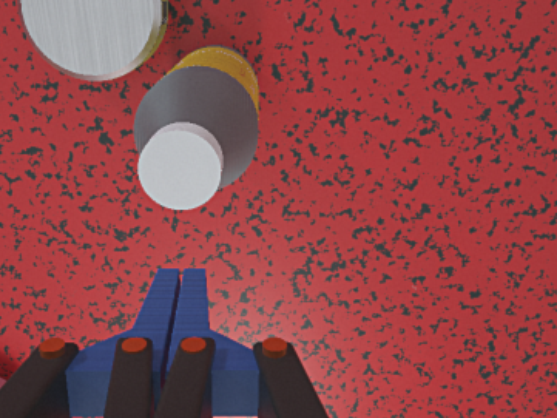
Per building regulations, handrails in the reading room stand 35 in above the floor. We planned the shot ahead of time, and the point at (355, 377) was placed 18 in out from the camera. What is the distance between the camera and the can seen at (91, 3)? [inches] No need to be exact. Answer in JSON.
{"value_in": 12}
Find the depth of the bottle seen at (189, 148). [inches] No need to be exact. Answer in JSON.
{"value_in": 8}
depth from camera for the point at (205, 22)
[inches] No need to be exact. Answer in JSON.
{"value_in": 14}
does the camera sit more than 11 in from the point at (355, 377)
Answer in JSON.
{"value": true}
